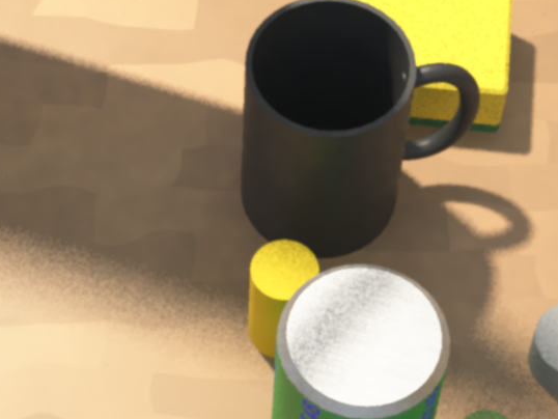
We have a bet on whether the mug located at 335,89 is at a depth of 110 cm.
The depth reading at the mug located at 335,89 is 104.3 cm.
